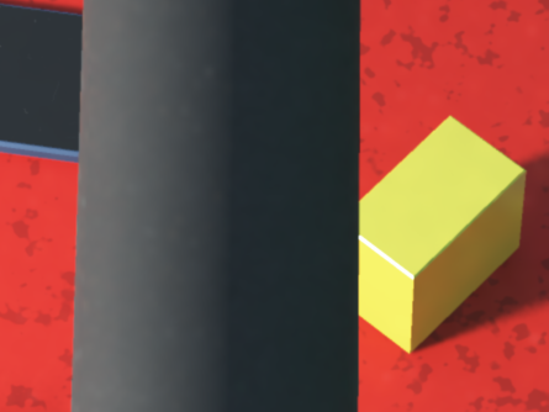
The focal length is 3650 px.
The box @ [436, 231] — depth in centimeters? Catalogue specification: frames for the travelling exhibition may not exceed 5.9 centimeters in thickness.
152.7 centimeters
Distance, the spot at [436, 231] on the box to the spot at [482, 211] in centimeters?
2.2 centimeters
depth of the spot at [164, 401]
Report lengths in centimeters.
93.5 centimeters
